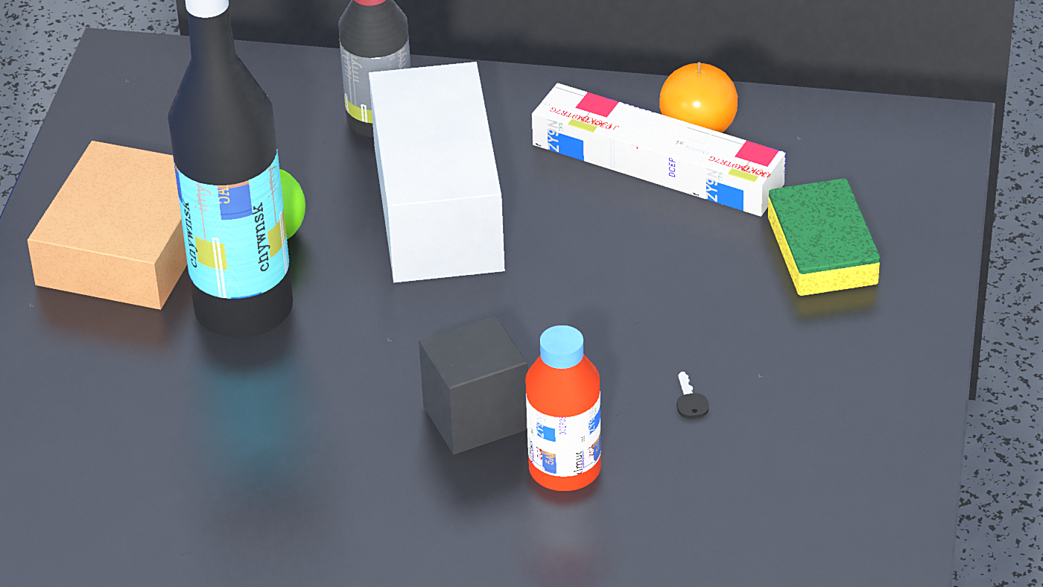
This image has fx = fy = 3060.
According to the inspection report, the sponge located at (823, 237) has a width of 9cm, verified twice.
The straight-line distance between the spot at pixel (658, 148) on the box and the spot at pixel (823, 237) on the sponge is 21cm.
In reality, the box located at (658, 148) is 7cm wide.
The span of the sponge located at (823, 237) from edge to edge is 9cm.
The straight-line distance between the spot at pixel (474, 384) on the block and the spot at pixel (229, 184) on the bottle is 30cm.
